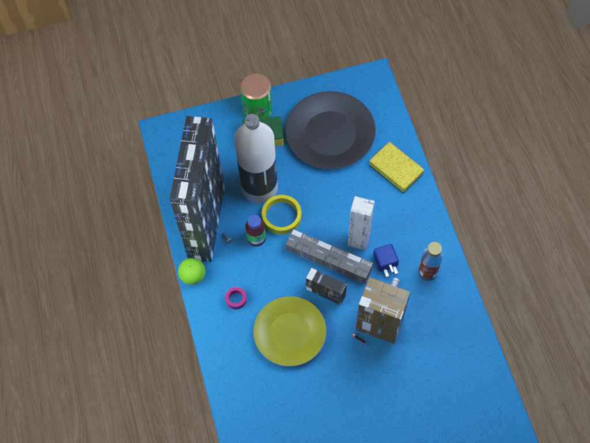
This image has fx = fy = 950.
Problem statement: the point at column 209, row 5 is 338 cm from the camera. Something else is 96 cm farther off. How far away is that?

That would be 434 cm.

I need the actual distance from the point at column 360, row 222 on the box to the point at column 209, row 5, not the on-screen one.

I get 157 cm.

